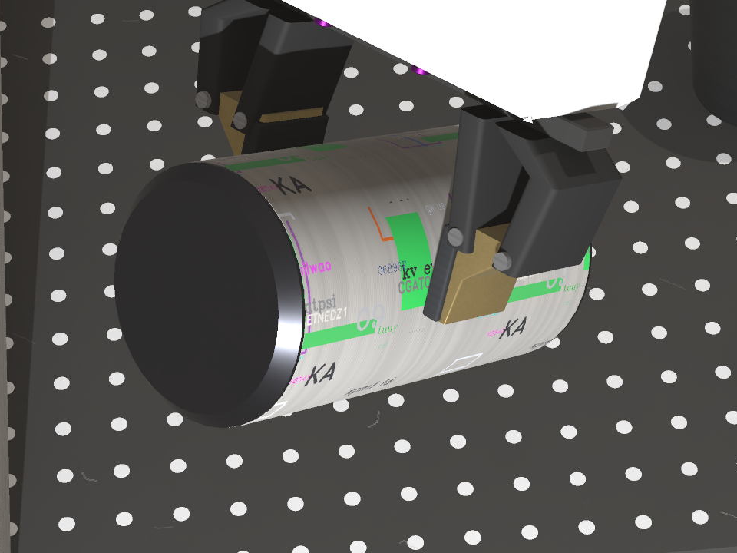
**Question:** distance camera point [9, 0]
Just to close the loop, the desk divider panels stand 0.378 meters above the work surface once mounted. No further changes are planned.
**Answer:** 1.053 meters

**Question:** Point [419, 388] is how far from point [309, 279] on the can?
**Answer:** 0.356 meters

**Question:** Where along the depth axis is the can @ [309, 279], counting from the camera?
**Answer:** 0.578 meters

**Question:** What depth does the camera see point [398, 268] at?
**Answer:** 0.602 meters

